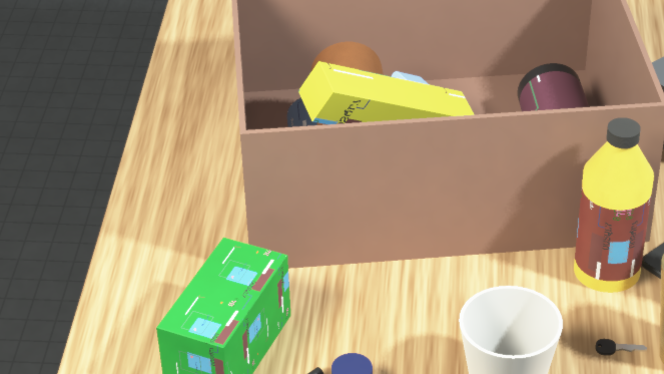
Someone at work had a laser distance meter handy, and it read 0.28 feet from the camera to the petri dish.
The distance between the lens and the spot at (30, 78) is 11.1 feet.
